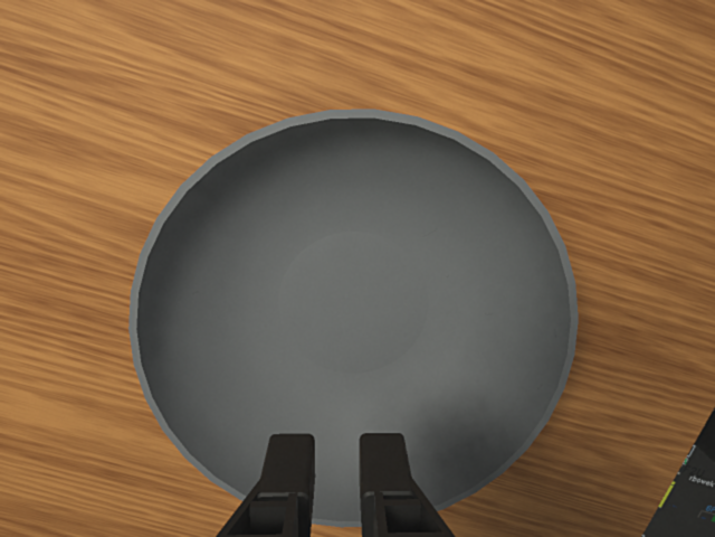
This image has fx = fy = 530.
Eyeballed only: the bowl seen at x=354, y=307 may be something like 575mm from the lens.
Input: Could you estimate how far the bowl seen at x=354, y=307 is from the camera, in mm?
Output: 252mm
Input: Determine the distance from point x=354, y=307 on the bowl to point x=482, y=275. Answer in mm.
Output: 61mm
